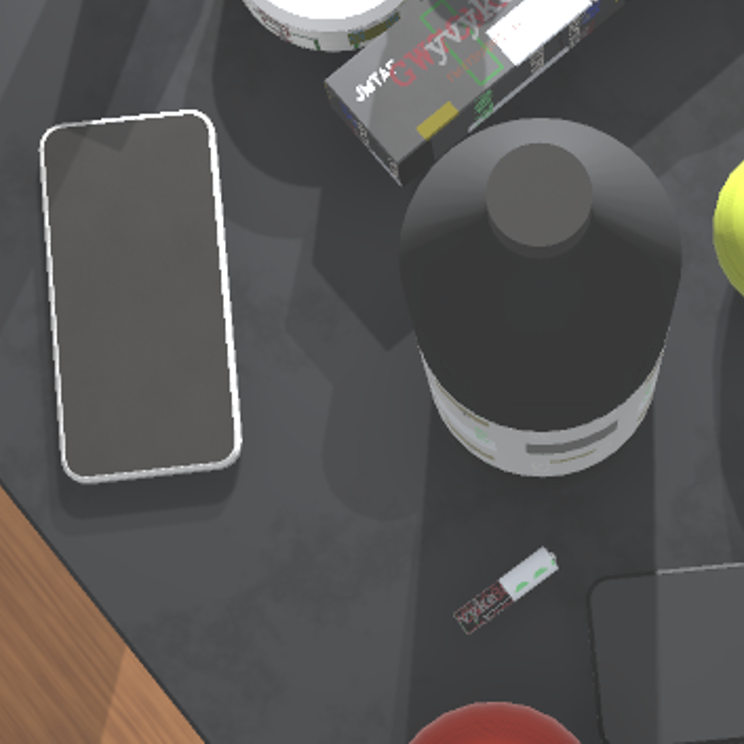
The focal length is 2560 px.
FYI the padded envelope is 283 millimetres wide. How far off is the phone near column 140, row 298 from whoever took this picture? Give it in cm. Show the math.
Actual span ≈ 7.0 cm
Opposite edges: (52, 304), (228, 289)
Apparent span = √((228 − 52)² + (304 − 289)²) = 177 px
Depth = focal length × actual span ÷ apparent span = 2560 × 7.0 ÷ 177 = 101.2 cm
